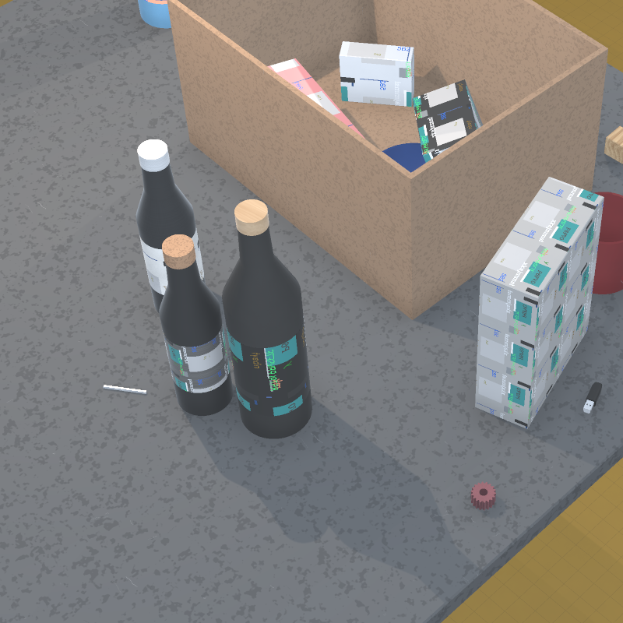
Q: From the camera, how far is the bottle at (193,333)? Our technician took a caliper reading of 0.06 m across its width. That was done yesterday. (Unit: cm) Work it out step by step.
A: Real span ≈ 6.0 cm (given)
Edges: (163, 330), (221, 319)
Span in pixels = √((221 - 163)² + (330 - 319)²) = 59 px
Focal length ≈ 1500 px
Depth = focal length × real span / span in pixels = 1500 × 6.0 / 59 = 152.5 cm
